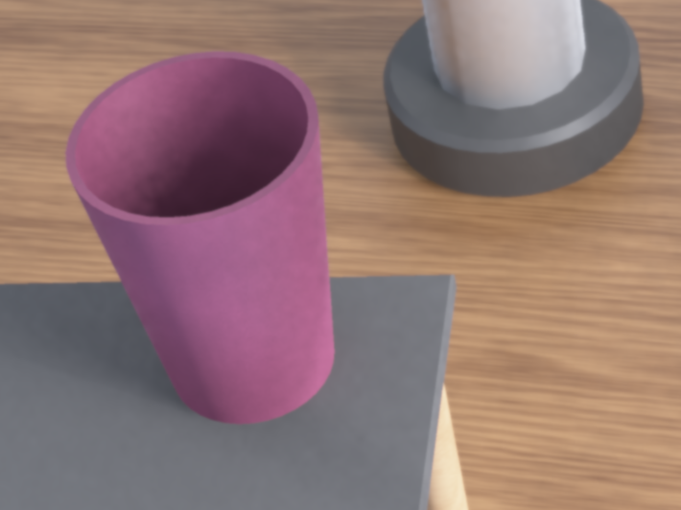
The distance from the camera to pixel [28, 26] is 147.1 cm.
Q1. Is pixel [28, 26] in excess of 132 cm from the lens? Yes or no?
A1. yes

